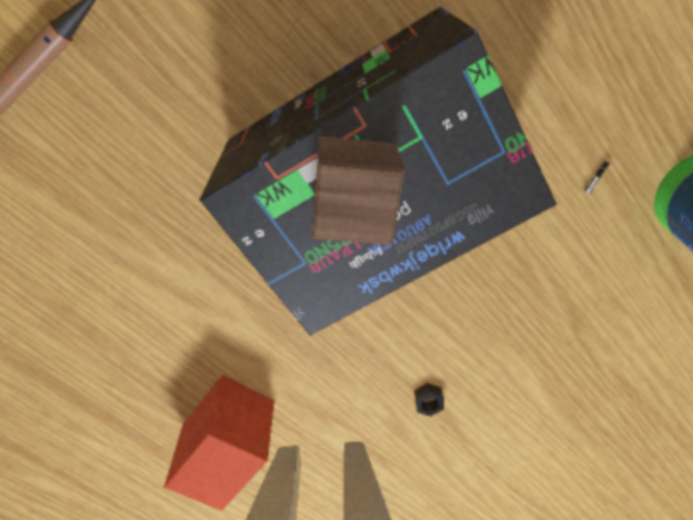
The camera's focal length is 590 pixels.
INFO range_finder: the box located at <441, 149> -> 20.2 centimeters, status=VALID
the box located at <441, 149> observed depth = 20.2 centimeters
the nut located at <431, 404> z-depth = 35 centimeters
